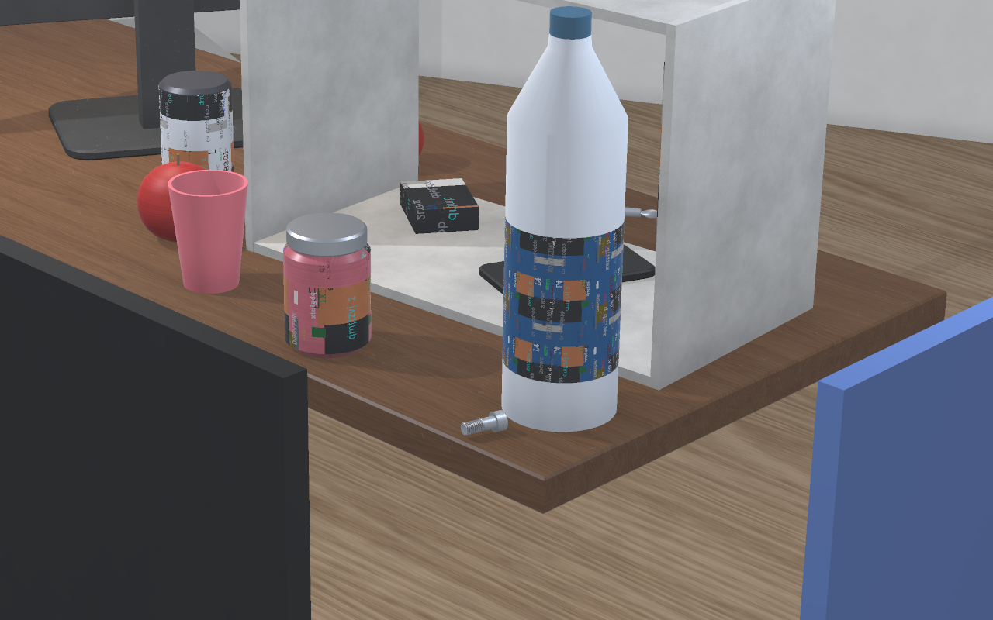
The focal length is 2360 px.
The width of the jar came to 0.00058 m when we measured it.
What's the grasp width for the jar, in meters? That 0.00058 m doesn't fit this picture. I'd estimate 0.07 m.
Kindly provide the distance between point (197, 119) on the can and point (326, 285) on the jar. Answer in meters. ~0.35 m.
